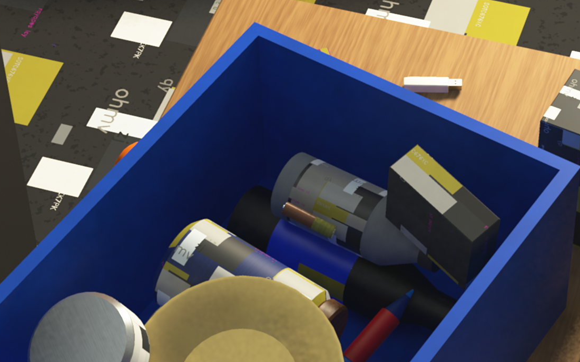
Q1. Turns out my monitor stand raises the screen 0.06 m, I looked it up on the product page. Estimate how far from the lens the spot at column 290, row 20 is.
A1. 1.97 m

